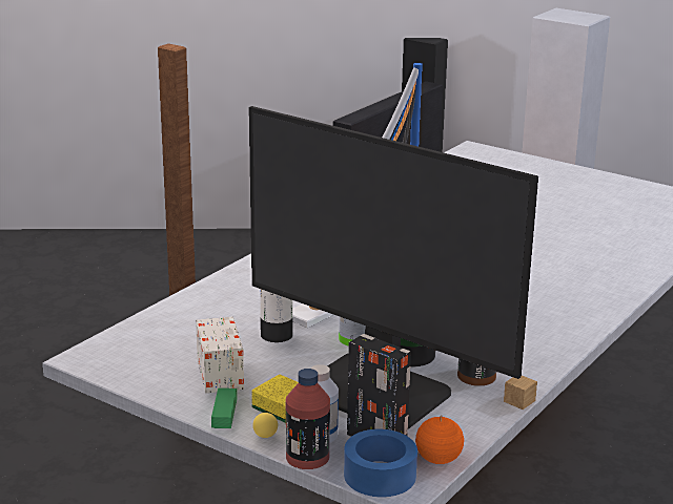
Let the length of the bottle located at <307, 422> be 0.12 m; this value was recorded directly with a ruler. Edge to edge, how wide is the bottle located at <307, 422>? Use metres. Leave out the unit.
0.05
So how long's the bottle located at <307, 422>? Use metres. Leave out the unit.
0.12
